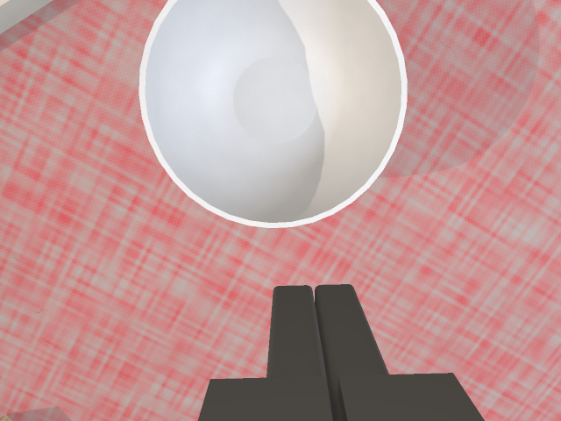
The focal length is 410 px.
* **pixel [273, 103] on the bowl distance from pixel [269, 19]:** 1.9 inches
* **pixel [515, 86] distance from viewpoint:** 10.3 inches
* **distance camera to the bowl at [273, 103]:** 10.3 inches
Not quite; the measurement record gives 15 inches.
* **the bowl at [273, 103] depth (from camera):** 15 inches
